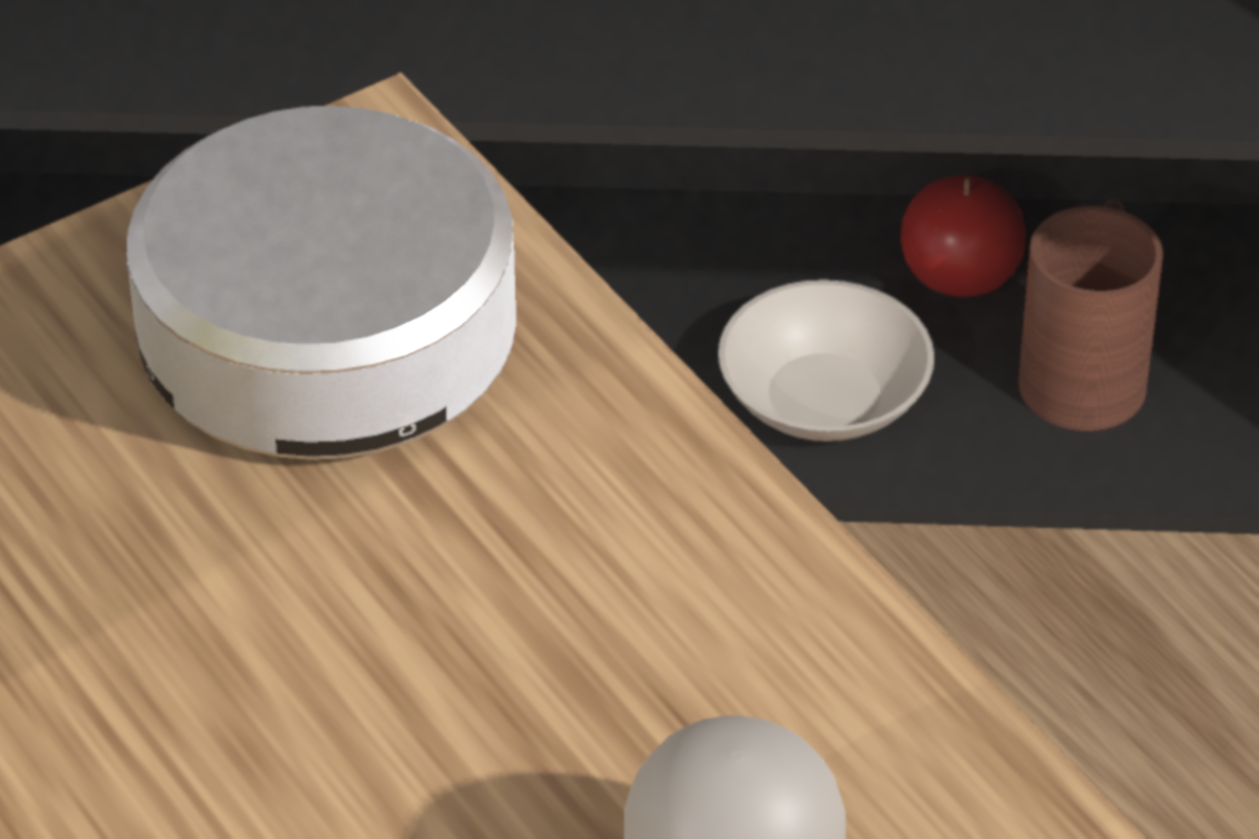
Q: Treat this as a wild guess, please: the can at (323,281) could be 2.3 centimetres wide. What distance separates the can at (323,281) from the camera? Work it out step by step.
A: Real span ≈ 8.3 cm
Opposite edges: (131, 288), (514, 277)
Apparent span = √((514 − 131)² + (288 − 277)²) = 383 px
Focal length ≈ 4090 px
Distance from the camera = focal length × real span / apparent span = 4090 × 8.3 / 383 = 88.6 cm
